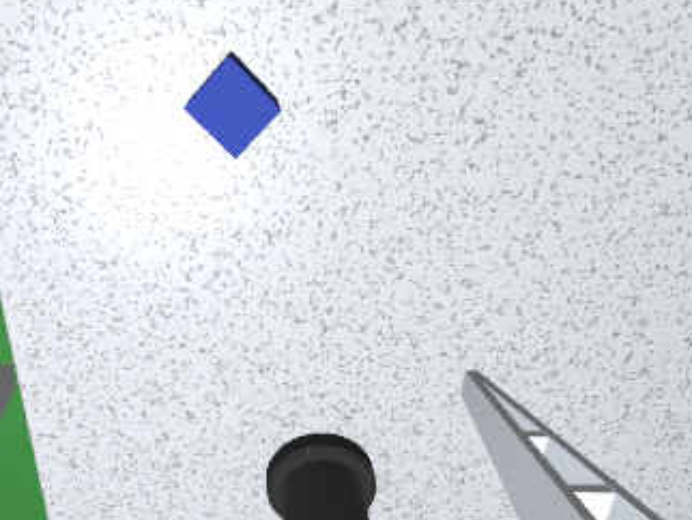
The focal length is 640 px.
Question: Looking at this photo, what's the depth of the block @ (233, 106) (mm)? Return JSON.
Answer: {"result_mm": 361}

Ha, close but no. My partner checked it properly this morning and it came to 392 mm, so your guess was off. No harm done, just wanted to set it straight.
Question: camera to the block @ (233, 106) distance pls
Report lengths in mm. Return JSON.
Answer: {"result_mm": 392}

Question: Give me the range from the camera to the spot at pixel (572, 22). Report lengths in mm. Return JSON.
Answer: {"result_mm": 466}

